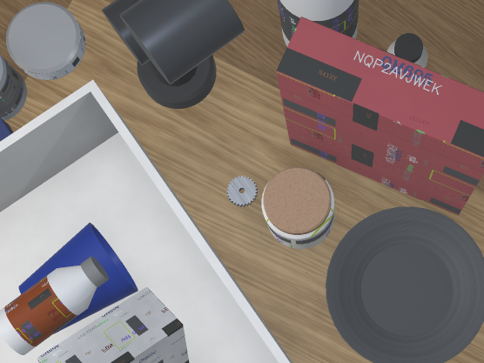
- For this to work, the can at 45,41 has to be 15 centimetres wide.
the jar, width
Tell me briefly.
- Around 7.5 centimetres across.
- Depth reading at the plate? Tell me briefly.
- Approximately 130.1 centimetres.
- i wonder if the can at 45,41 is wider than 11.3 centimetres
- No
